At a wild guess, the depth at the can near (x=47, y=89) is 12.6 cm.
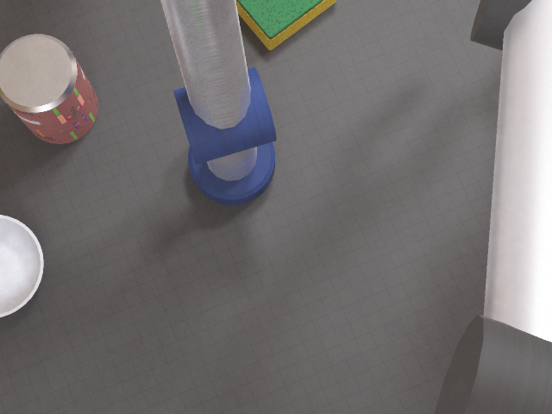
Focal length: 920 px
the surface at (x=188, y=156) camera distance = 88.5 cm
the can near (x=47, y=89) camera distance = 81.6 cm
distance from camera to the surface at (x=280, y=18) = 91 cm
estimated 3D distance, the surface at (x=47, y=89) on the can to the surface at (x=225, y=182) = 18.4 cm
